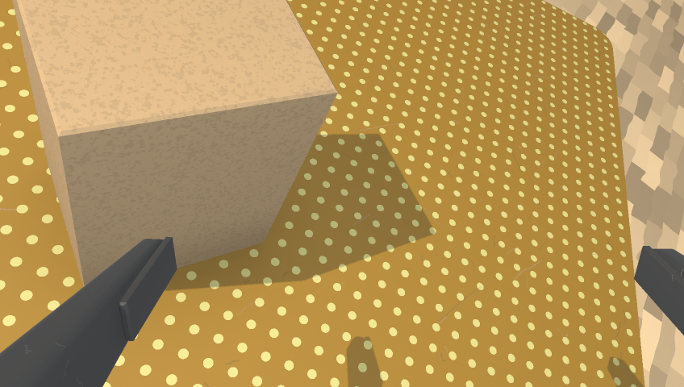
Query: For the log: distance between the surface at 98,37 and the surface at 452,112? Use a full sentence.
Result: The surface at 98,37 and the surface at 452,112 are 22.3 cm apart.
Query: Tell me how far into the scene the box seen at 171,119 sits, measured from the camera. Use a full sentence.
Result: The distance from the camera to the box seen at 171,119 is 12.3 cm.
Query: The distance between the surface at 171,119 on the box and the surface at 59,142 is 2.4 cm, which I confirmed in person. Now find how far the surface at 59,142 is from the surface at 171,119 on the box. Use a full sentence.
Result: From the surface at 171,119 on the box to the surface at 59,142 it is 2.4 cm.
